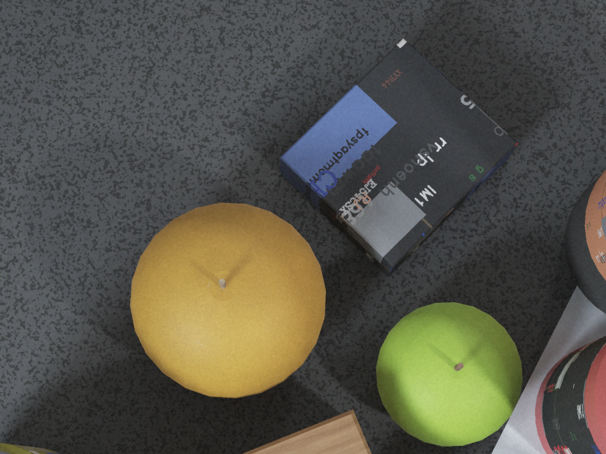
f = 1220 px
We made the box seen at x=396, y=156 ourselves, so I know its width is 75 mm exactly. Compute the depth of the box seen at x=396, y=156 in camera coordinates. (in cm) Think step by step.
Physical size = 7.5 cm (as stated)
Edge pixels: (331, 221), (460, 91)
Size in the image = √((460 − 331)² + (221 − 91)²) = 183 px
Distance = focal length × physical size ÷ size in the image = 1220 × 7.5 ÷ 183 = 50.0 cm
